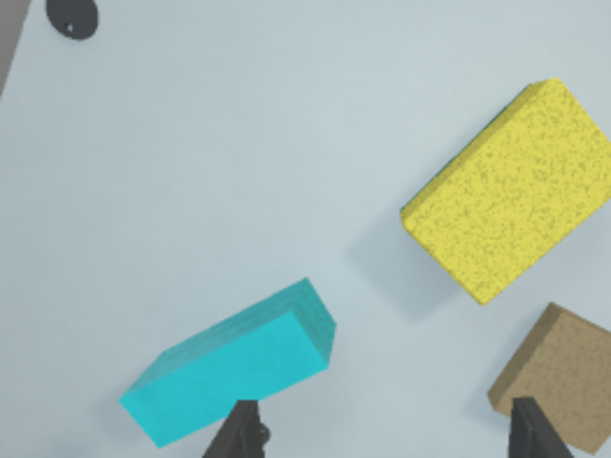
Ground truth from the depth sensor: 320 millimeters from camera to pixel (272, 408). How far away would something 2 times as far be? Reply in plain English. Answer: That comes to 640 millimeters.
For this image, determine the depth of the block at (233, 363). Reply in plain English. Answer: That's 250 millimeters.
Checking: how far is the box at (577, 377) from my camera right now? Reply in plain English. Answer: 255 millimeters.
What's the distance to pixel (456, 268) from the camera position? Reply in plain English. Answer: 235 millimeters from the camera.
